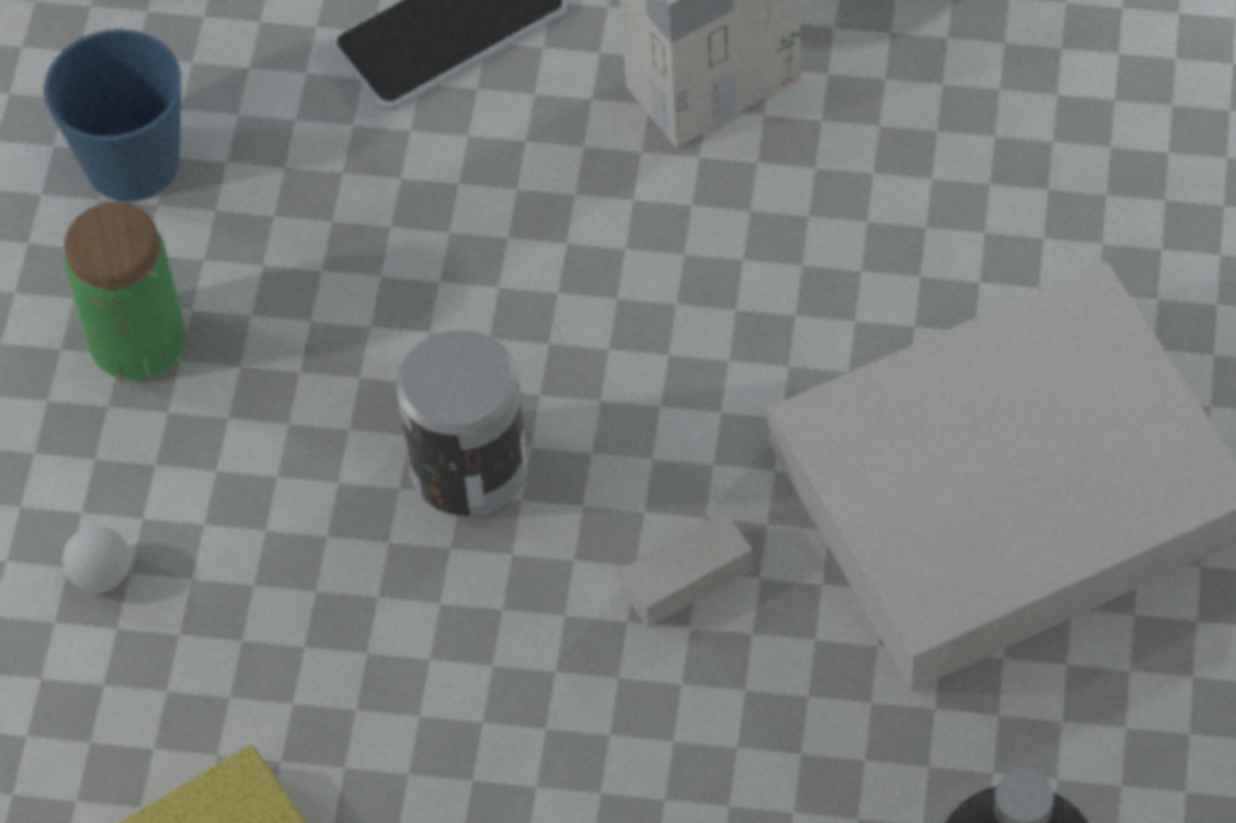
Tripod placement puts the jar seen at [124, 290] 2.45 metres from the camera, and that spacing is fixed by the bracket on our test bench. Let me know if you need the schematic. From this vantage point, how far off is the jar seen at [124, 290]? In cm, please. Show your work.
Depth = 245.0 cm (from the question)
So the depth is 245.0 cm.
